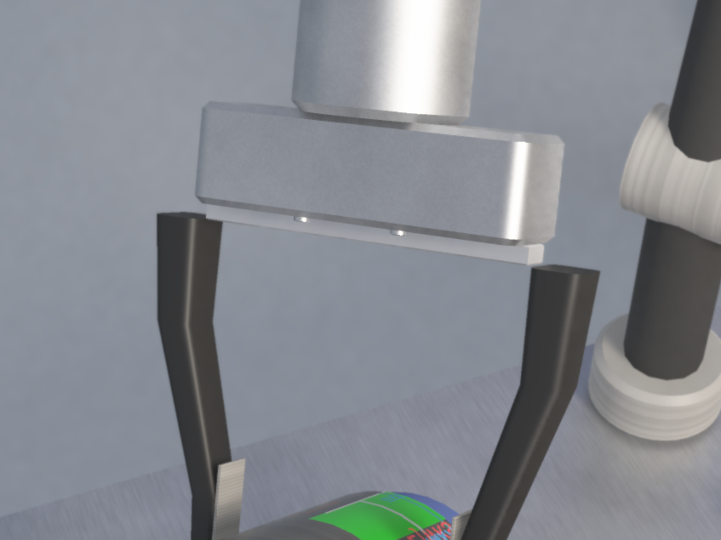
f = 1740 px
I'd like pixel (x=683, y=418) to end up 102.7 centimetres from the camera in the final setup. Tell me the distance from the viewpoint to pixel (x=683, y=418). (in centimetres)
93.1
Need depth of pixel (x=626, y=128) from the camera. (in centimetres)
233.6
